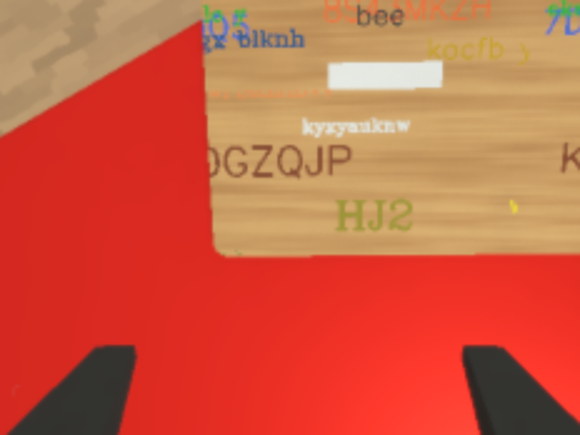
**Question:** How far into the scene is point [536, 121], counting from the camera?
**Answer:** I'd estimate 0.313 m.

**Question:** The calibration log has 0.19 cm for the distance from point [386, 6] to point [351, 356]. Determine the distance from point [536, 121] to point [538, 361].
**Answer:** About 0.139 m.

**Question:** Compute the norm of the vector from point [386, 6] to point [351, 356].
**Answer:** It looks closer to 0.193 m, so I'd double-check that 0.19 cm.

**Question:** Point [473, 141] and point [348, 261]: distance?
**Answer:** approx 0.093 m

